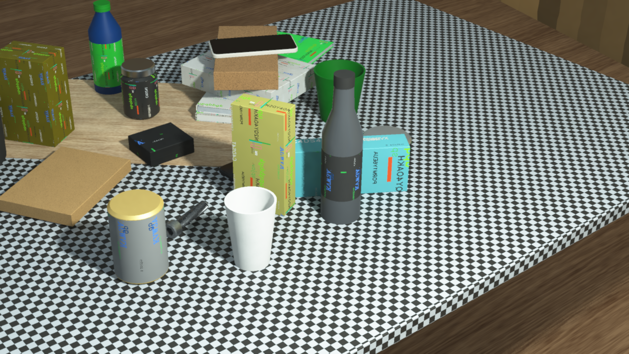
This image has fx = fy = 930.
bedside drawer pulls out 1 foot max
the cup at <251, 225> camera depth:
4.1 feet.
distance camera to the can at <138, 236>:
4 feet.
